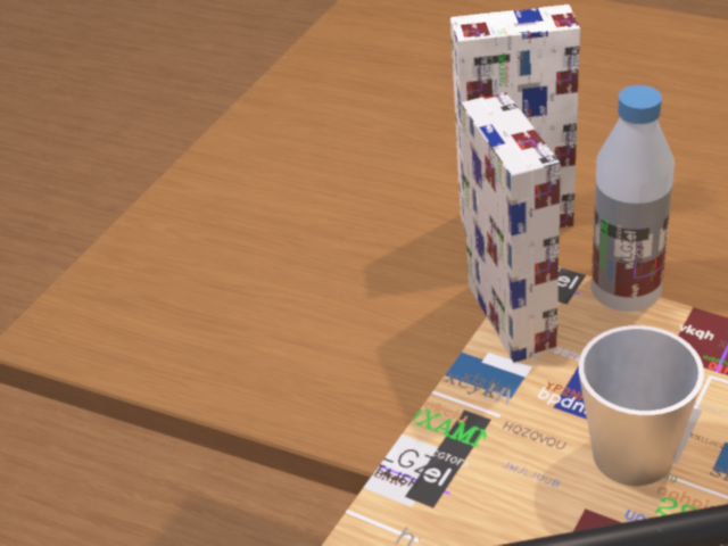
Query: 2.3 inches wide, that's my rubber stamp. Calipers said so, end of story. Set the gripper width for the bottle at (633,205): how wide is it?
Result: 2.2 inches
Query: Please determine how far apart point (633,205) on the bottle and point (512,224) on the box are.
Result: 4.2 inches
